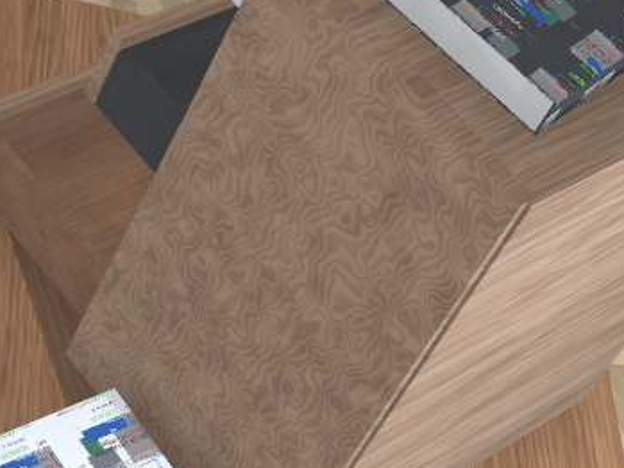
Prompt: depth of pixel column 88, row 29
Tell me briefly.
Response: Relative to the camera, pixel column 88, row 29 sits at a depth of 224cm.

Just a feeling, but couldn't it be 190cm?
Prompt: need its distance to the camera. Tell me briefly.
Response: Pixel column 88, row 29 sits 224cm from the camera.

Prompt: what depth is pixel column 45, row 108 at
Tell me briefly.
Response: The z-distance from the camera to pixel column 45, row 108 is 204cm.

